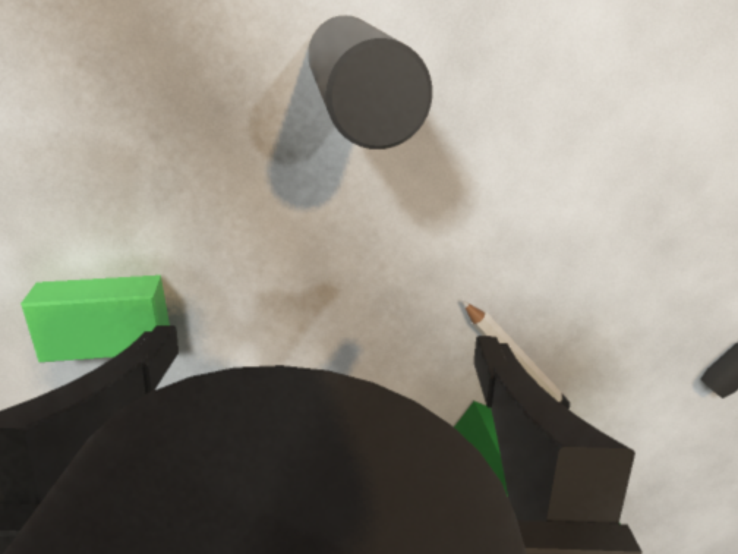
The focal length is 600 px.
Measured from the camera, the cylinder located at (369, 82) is 14 cm away.
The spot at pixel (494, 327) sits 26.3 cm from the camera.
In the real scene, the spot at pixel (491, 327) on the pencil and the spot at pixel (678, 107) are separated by 11.6 cm, point to point.
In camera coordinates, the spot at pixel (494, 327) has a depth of 26.3 cm.
